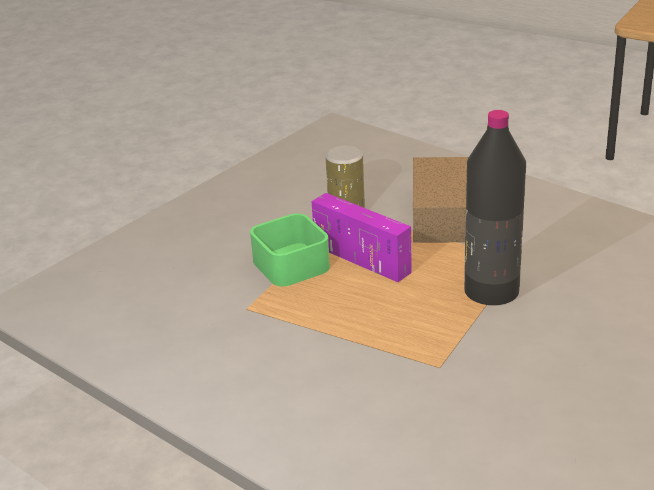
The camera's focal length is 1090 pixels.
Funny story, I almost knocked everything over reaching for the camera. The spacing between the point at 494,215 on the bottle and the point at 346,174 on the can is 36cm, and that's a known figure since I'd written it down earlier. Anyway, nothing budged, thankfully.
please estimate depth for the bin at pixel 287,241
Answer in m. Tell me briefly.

The depth is 1.89 m.

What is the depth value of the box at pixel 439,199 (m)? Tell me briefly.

The depth is 1.87 m.

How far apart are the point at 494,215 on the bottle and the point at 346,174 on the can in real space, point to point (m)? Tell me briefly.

Straight line: 0.36 m.

